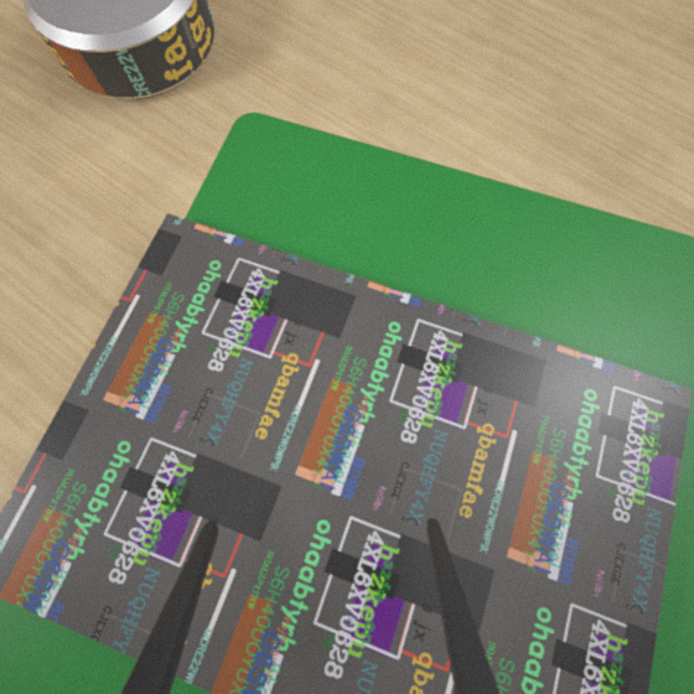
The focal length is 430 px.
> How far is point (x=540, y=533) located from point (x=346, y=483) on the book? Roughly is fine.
0.07 m
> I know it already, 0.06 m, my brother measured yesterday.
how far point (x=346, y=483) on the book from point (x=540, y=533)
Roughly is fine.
0.06 m
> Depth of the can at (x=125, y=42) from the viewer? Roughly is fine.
0.16 m
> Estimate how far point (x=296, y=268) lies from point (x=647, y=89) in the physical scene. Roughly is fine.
0.17 m
